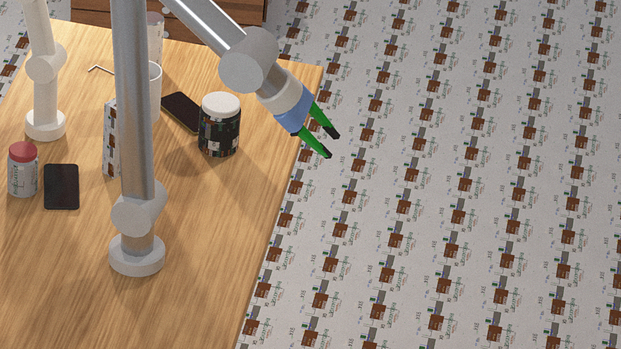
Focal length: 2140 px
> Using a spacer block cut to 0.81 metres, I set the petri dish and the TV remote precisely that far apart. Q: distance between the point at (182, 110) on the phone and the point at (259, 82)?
About 0.9 metres.
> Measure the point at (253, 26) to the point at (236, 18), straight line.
About 2.64 metres.
